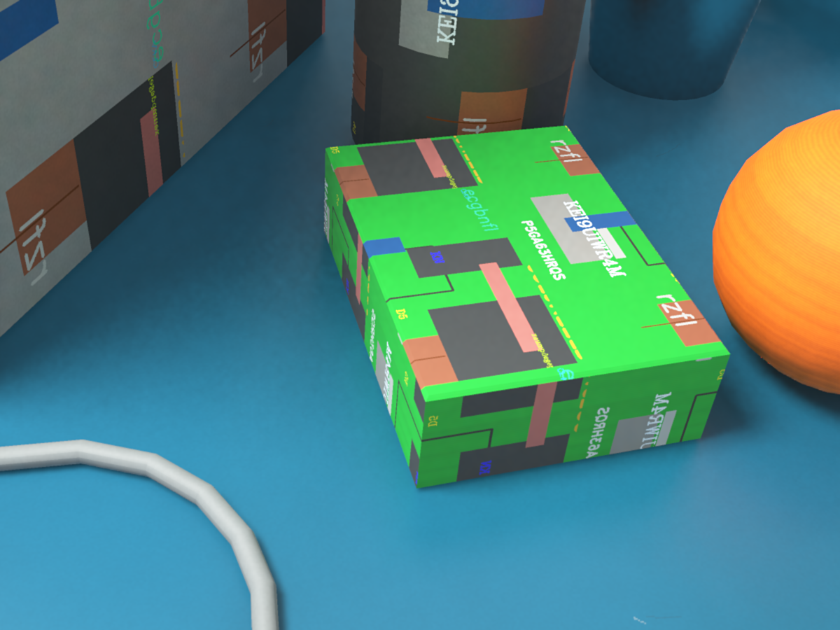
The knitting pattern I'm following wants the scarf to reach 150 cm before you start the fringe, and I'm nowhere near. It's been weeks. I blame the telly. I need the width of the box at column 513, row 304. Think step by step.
Distance from the camera: about 24.8 cm
Edge pixels: (356, 320), (666, 265)
Size in the image = sqrt((666 - 356)^2 + (320 - 265)^2) = 315 px
Focal length: about 1070 px
Real size = distance from the camera * size in the image / focal length = 24.8 * 315 / 1070 = 7.3 cm
